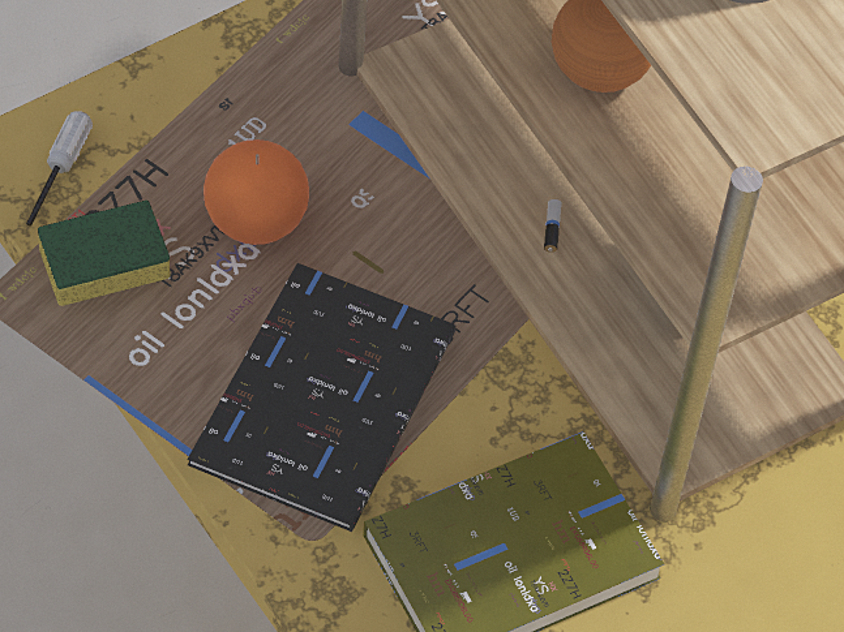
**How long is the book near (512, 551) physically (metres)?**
about 0.18 m

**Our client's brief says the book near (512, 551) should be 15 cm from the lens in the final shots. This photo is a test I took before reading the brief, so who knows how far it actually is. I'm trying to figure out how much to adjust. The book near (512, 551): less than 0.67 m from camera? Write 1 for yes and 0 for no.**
0

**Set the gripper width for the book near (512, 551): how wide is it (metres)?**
about 0.13 m

